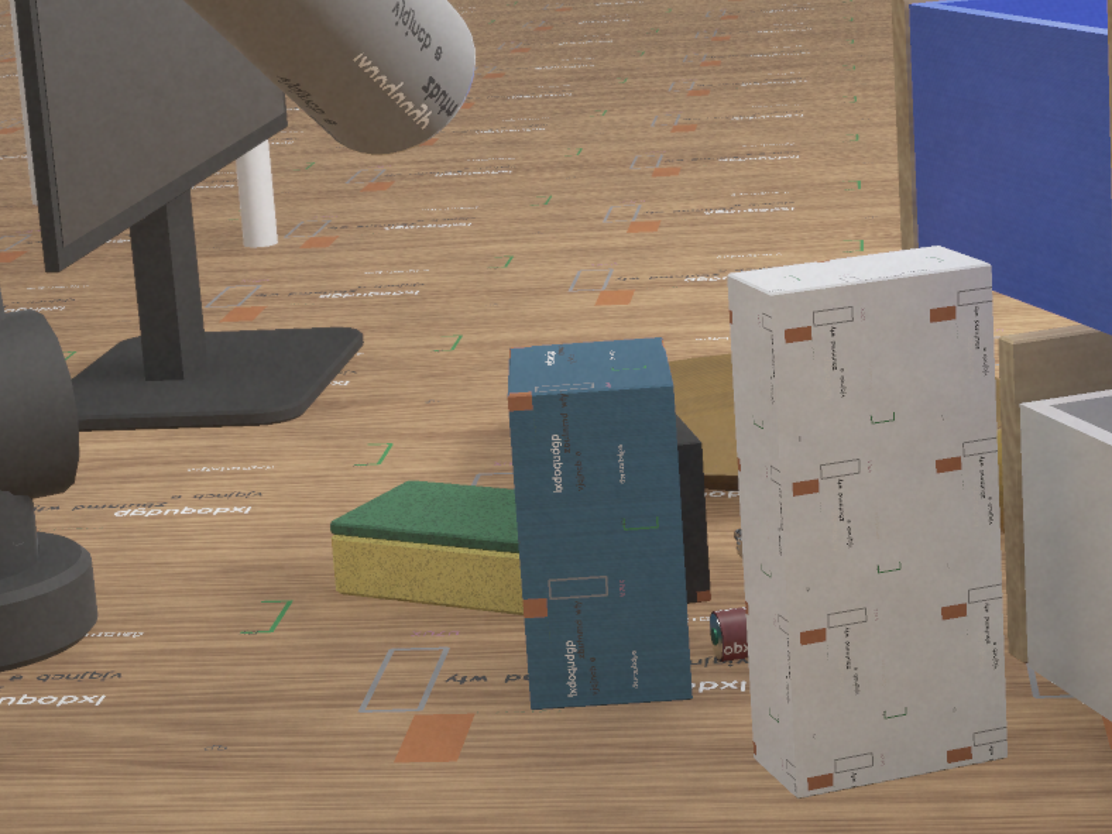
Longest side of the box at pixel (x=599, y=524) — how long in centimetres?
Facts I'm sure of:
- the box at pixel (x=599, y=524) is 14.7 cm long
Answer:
14.7
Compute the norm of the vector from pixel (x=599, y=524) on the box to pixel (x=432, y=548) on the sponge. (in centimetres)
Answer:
16.2
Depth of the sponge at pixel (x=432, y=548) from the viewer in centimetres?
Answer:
112.4
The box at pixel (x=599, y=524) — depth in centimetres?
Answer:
98
